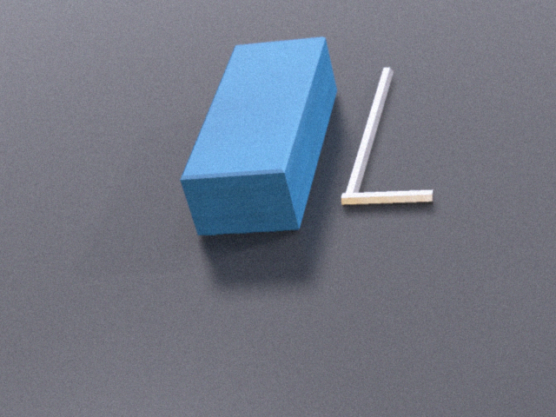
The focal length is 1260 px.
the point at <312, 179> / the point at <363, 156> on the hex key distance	19 millimetres
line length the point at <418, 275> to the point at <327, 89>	102 millimetres
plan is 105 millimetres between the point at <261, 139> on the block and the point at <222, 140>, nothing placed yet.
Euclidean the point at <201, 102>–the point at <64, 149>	54 millimetres
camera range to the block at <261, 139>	402 millimetres
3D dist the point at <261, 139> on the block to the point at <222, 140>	13 millimetres
